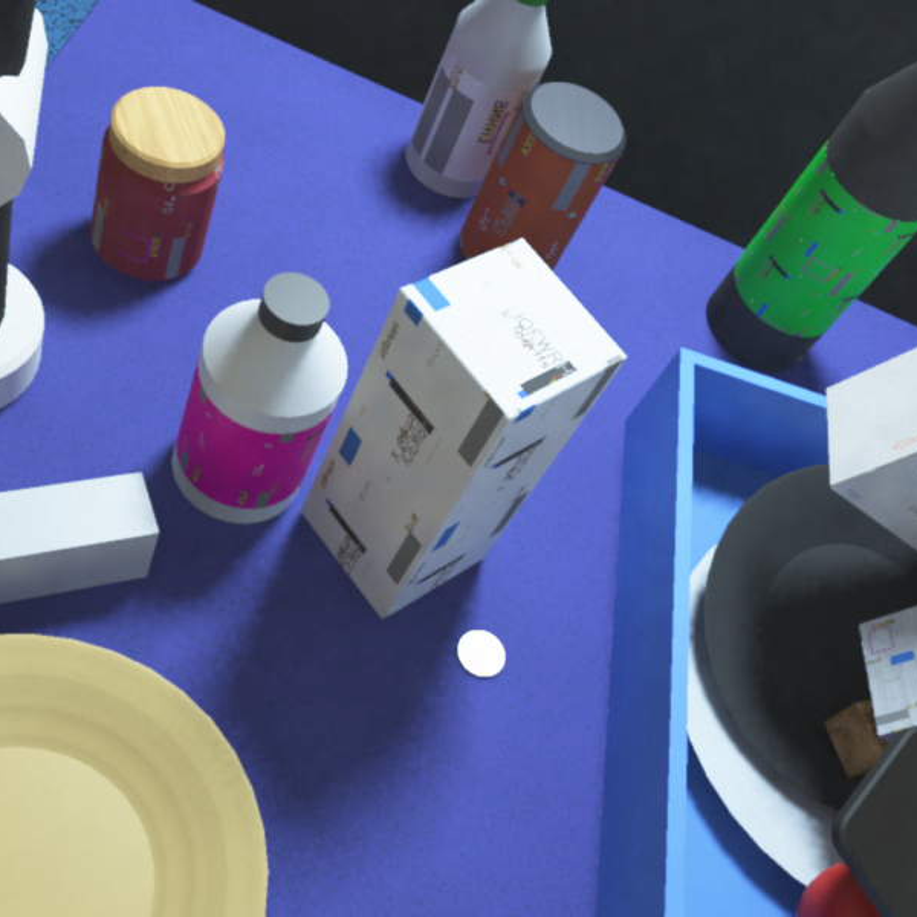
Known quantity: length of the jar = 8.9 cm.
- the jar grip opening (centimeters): 5.1
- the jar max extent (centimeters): 8.9
